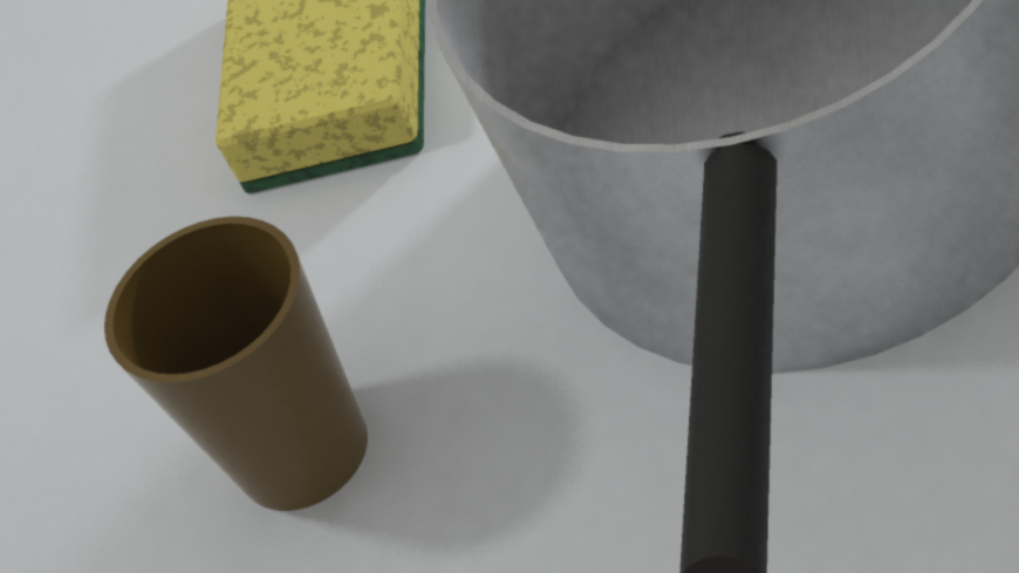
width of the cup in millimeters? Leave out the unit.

58

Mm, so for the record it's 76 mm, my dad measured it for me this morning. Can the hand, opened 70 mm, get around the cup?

no

